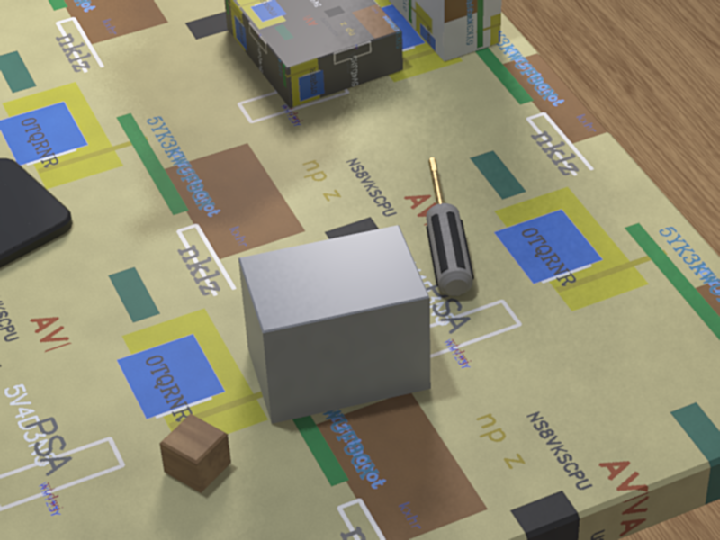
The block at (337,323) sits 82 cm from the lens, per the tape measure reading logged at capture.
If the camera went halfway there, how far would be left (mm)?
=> 410
